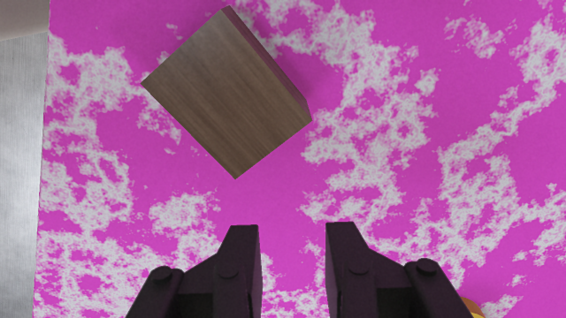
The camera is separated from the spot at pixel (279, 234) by 0.26 m.
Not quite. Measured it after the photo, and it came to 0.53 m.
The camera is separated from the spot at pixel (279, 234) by 0.53 m.
